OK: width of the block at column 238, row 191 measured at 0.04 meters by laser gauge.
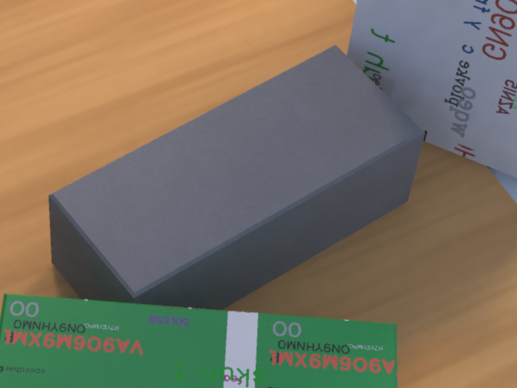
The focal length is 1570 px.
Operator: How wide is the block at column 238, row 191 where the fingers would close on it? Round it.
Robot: Based on your figure, 0.04 meters.
